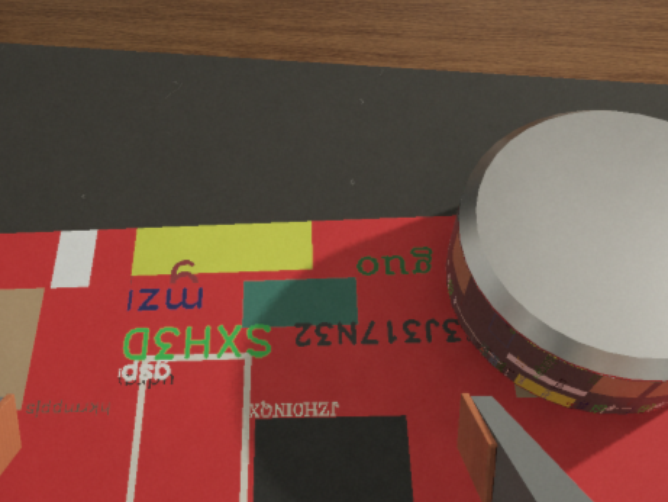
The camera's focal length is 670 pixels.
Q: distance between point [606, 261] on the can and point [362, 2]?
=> 121cm
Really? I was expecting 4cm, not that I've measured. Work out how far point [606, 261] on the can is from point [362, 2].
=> 121cm
